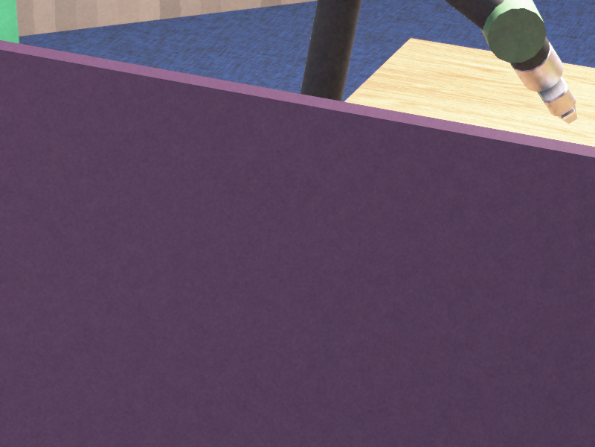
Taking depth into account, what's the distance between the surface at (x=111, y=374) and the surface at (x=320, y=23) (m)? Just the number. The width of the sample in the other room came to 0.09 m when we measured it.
0.88

